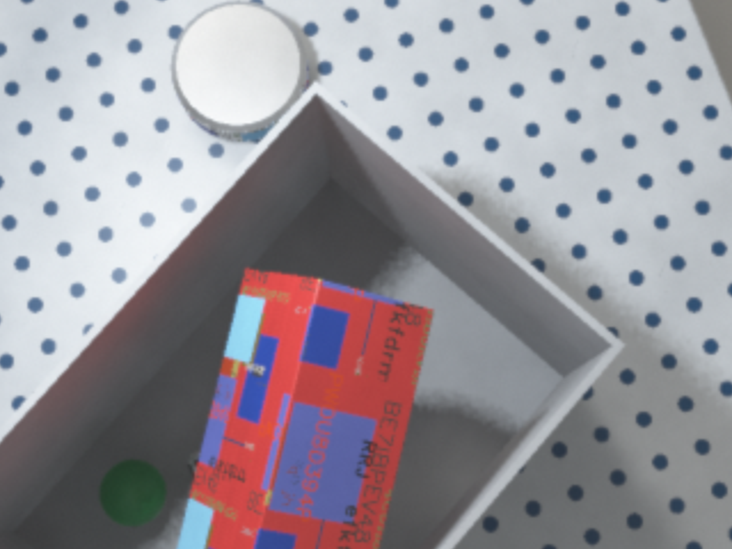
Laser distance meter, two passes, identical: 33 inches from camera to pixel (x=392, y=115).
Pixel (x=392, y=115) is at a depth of 33 inches.
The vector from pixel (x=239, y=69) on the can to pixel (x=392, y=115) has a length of 3 inches.
